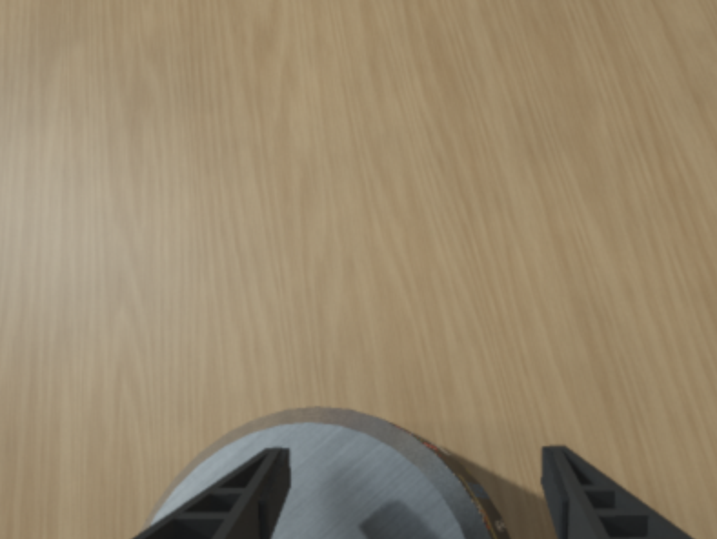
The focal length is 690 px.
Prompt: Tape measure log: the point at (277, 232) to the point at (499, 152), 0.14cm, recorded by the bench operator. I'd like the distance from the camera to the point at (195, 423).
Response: Maybe 20.2cm.

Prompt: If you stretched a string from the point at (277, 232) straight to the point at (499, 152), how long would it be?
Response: That 0.14cm doesn't fit this picture. I'd estimate 7.1cm.

